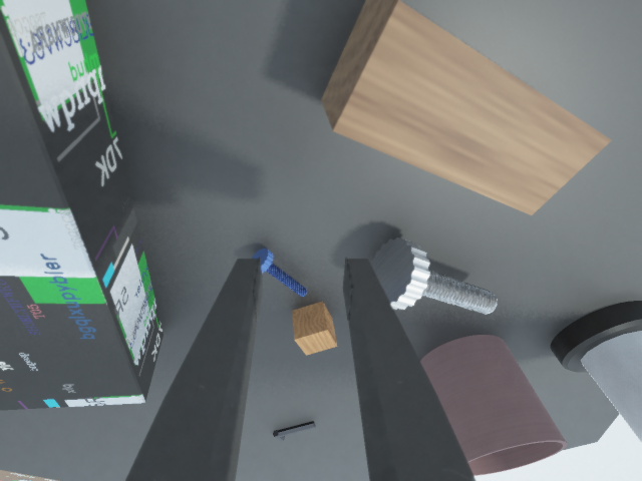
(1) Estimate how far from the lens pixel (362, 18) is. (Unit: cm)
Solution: About 10.7 centimetres.
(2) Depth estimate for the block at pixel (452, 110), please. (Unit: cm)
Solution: About 10.7 centimetres.
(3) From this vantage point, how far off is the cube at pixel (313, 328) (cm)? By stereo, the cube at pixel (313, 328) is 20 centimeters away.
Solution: 20 centimetres.
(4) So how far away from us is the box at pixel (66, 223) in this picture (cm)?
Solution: About 9.7 centimetres.
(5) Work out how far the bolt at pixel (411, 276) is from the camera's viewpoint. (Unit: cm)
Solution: About 15.6 centimetres.
